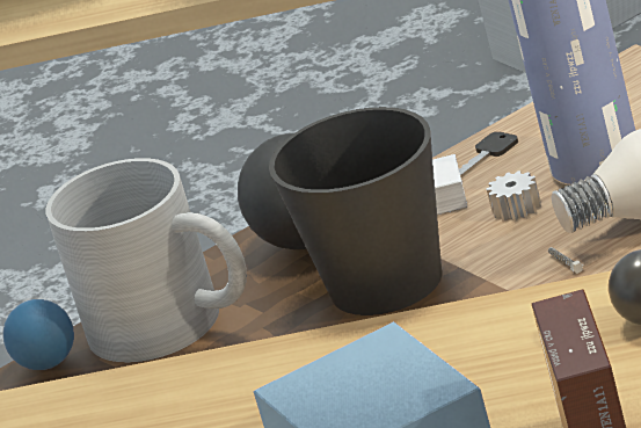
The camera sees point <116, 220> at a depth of 6.8 feet.
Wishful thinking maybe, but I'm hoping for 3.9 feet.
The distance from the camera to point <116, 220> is 6.8 feet.
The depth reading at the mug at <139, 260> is 6.6 feet.
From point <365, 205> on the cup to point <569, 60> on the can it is 0.5 feet.
